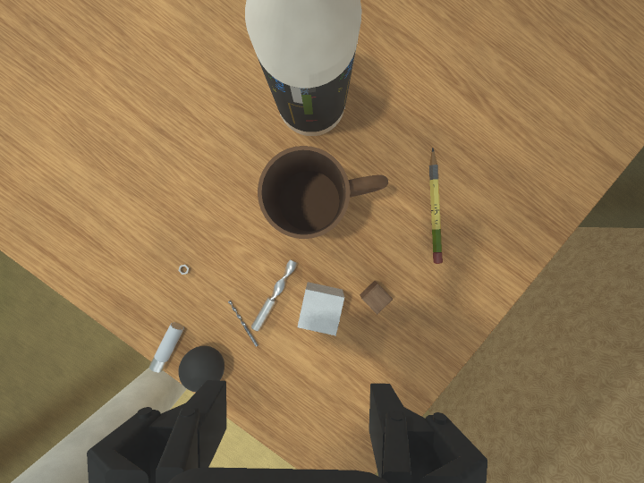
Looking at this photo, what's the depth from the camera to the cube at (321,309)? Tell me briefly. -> I'd say 11.8 in.
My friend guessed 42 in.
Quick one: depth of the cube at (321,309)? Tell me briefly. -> Around 11.8 in.
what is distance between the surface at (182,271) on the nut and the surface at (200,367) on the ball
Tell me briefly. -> About 3.8 in.
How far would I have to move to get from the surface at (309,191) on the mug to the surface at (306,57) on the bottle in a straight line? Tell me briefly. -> That's roughly 6.1 in.
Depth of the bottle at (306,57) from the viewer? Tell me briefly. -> The camera is 7.1 in from the bottle at (306,57).
